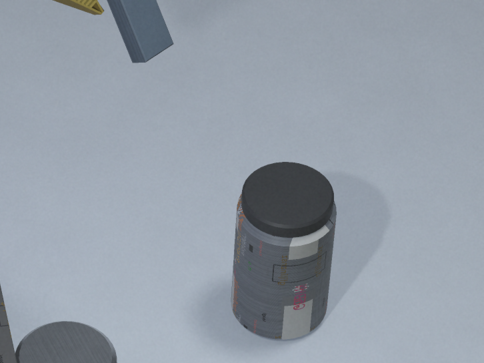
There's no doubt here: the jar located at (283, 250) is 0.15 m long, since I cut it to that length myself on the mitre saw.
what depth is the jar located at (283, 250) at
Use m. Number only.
2.15
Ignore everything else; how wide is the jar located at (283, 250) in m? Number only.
0.08
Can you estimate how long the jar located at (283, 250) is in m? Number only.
0.15
